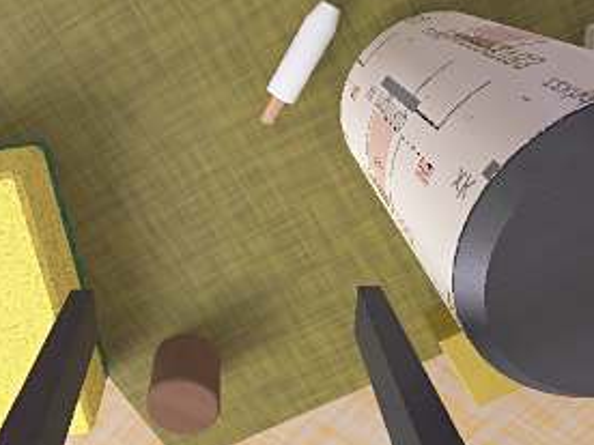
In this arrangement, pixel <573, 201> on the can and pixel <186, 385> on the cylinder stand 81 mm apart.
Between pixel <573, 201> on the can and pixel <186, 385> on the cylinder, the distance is 81 mm.
